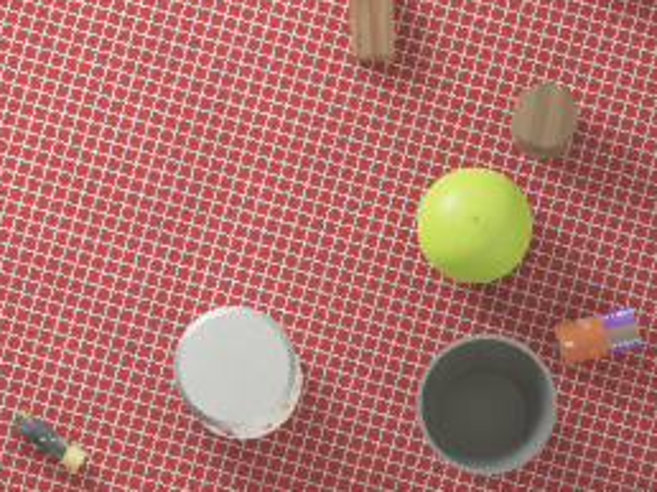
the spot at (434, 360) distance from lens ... 2.1 meters
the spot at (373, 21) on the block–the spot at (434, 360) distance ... 0.23 meters
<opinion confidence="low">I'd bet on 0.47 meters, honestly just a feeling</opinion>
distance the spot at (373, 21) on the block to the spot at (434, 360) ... 0.23 meters
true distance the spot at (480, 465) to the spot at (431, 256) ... 0.13 meters
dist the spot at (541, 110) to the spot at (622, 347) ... 0.16 meters
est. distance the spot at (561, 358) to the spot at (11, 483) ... 0.35 meters
